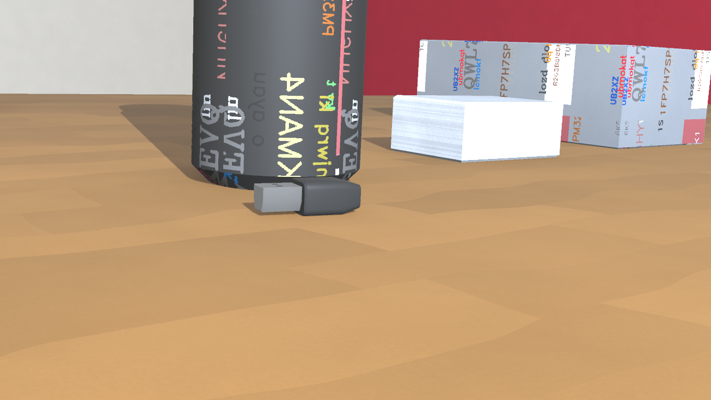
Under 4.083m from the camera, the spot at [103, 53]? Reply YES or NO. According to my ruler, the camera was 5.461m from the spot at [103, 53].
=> NO
